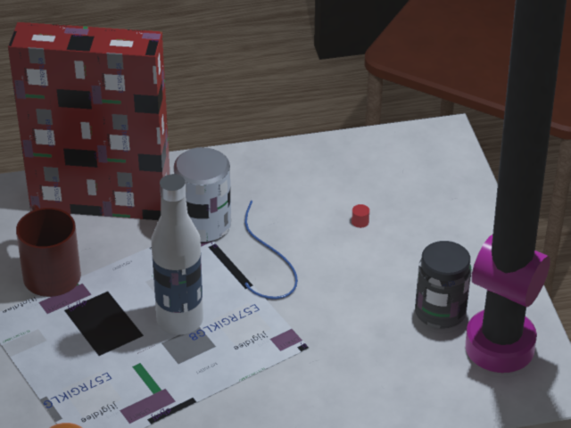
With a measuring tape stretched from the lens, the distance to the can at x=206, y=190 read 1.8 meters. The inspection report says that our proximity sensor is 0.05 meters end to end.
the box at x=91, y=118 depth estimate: 1.79 meters
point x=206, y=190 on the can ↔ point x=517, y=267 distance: 0.38 meters
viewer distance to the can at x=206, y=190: 1.8 meters
